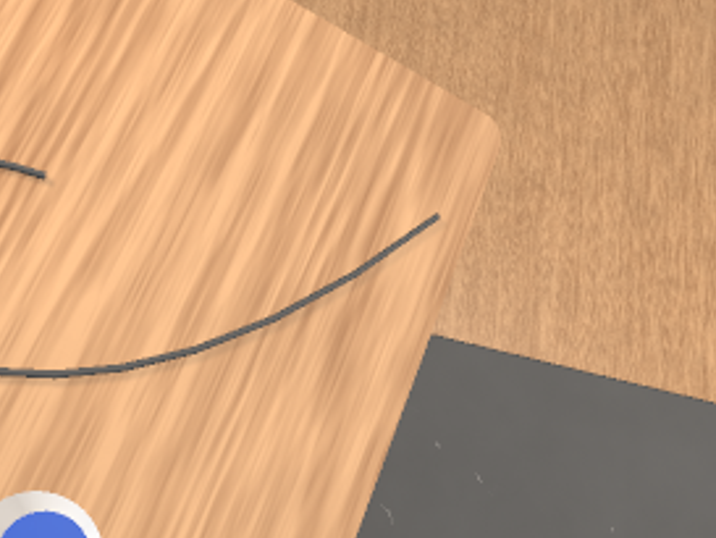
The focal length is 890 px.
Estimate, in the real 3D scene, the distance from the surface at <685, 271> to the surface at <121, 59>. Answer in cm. 140.3 cm
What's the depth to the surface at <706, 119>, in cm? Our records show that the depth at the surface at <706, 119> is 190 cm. 190 cm
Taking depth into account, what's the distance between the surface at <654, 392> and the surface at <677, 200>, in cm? 129.3 cm
